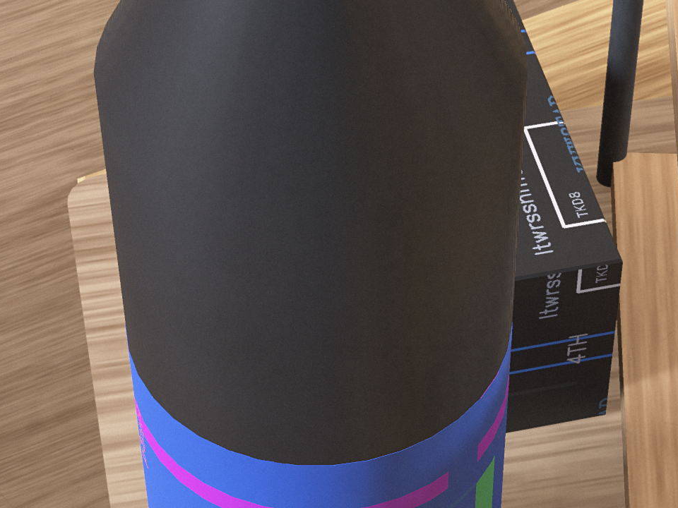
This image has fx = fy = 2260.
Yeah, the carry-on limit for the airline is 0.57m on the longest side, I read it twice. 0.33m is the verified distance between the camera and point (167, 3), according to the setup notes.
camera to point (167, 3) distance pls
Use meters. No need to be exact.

0.33m

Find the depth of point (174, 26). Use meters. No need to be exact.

approximately 0.33m

